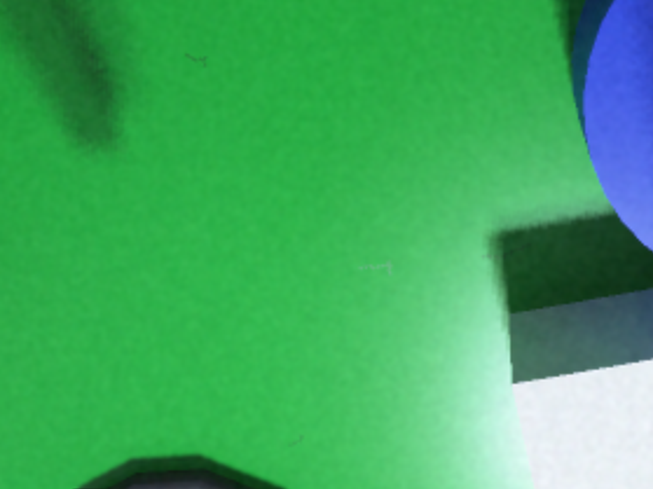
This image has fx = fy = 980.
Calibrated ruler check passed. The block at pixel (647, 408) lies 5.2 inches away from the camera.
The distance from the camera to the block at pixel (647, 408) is 5.2 inches.
